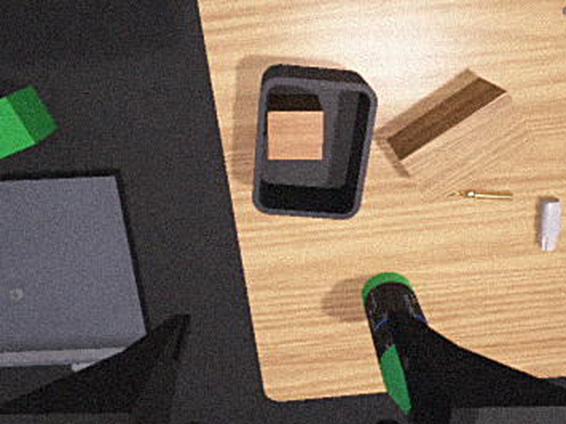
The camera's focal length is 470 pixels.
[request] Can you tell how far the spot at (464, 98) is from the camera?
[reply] 35cm
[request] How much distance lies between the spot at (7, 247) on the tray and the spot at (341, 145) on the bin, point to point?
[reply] 32cm
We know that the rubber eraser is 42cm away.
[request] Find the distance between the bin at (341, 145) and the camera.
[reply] 39cm
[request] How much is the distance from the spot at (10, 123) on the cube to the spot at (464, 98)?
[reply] 34cm
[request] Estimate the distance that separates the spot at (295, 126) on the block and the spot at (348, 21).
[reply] 9cm
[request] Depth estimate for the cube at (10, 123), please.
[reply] 34cm
